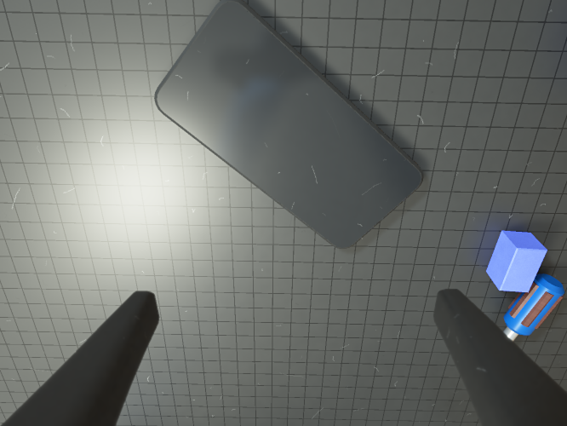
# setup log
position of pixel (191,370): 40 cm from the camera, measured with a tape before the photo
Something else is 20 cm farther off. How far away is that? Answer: That comes to 60 cm.
